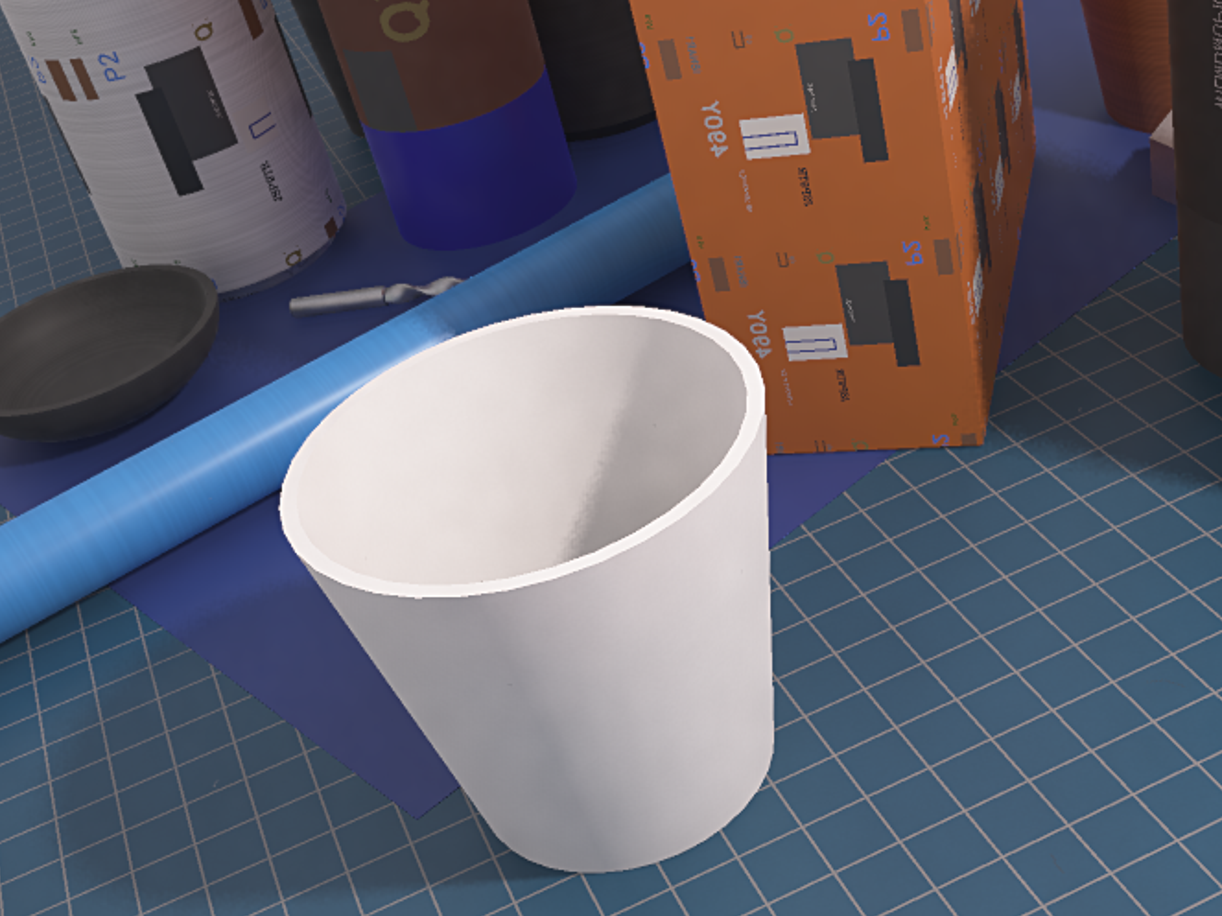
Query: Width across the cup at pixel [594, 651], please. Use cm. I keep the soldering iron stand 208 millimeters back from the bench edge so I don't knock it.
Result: 7.5
